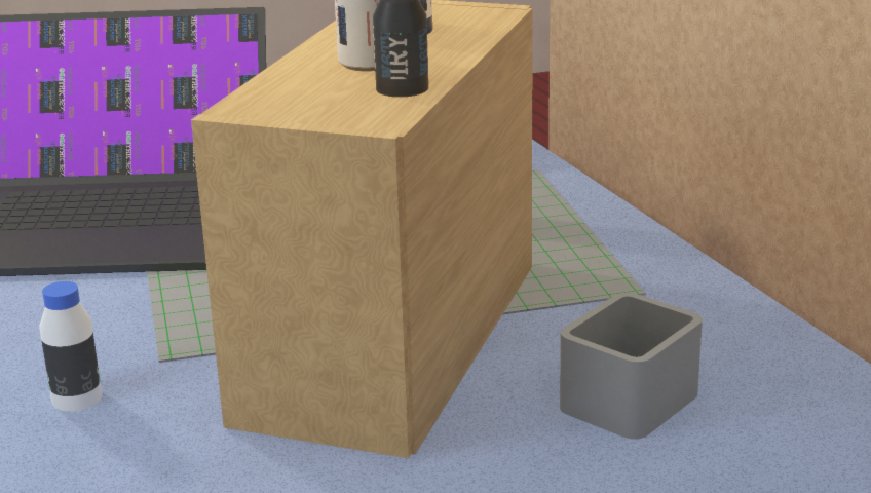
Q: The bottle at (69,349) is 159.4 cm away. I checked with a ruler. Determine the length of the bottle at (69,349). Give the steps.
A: Depth = 159.4 cm, as given
Edge pixels: (58, 281), (79, 410)
Span in the image = √((79 − 58)² + (410 − 281)²) = 131 px
Focal length ≈ 1400 px
True span = depth × span in the image / focal length = 159.4 × 131 / 1400 = 14.9 cm
